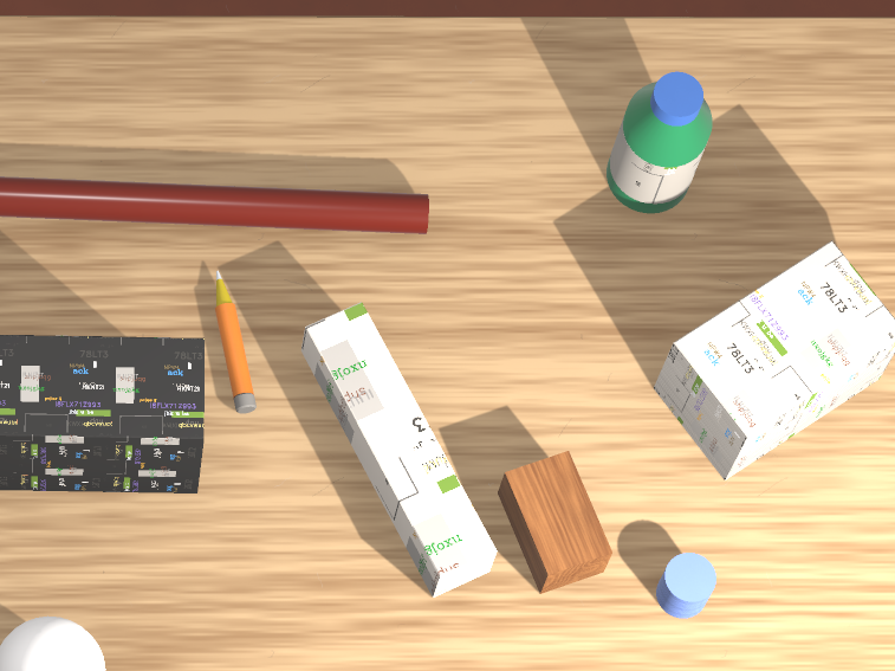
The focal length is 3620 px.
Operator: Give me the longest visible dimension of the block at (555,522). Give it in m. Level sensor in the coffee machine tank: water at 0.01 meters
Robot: 0.07
